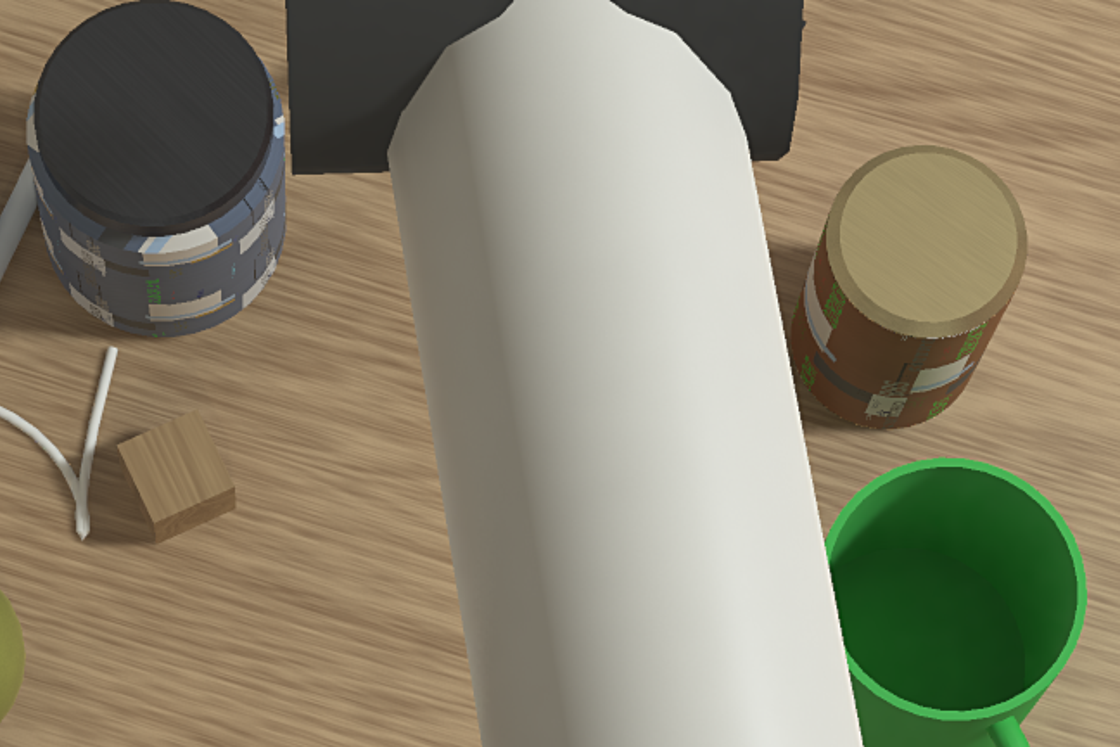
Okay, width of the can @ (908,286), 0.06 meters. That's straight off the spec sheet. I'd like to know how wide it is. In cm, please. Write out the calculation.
Real span = 6.0 cm (as stated)
No estimate is needed, so the answer is 6.0 cm.
